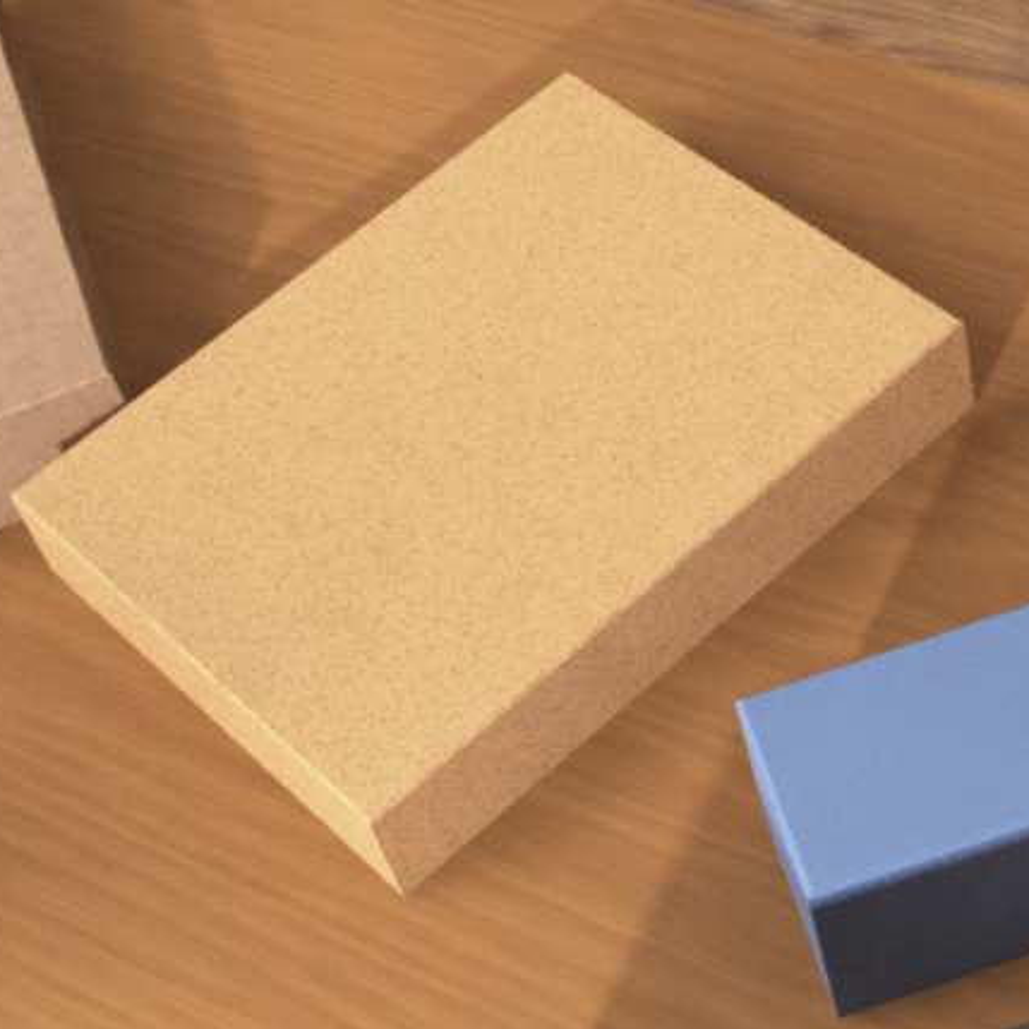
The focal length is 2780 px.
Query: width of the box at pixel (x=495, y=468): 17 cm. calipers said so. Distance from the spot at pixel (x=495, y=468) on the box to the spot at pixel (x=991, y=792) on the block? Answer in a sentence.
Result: Taking depth into account, the spot at pixel (x=991, y=792) on the block and the spot at pixel (x=495, y=468) on the box are 14.5 cm apart.
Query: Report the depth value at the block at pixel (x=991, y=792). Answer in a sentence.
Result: The z-distance from the camera to the block at pixel (x=991, y=792) is 49.9 cm.
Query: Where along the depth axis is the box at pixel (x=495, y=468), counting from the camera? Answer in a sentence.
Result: The camera is separated from the box at pixel (x=495, y=468) by 59.2 cm.
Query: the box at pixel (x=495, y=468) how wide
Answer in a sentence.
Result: The physical width of the box at pixel (x=495, y=468) comes out to 17 cm.
